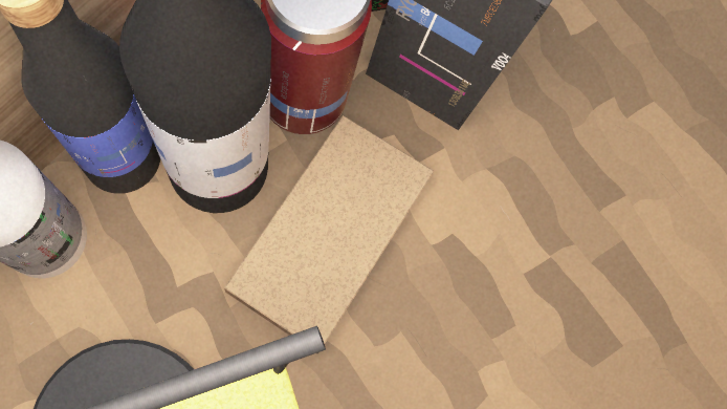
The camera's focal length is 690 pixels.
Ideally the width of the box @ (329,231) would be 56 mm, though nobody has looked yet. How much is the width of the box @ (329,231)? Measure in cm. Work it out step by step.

Depth ≈ 49.3 cm
Edge pixels: (283, 203), (375, 261)
Apparent size = √((375 − 283)² + (261 − 203)²) = 109 px
Real size = depth × apparent size / focal length = 49.3 × 109 / 690 = 7.8 cm
